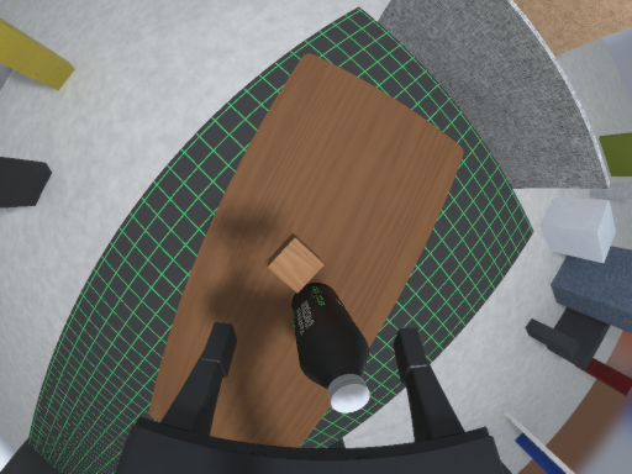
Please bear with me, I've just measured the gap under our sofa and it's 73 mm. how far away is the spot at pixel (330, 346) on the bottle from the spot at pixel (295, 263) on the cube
119 mm
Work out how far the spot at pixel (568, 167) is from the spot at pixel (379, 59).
445 mm
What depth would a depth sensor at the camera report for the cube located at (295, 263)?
308 mm
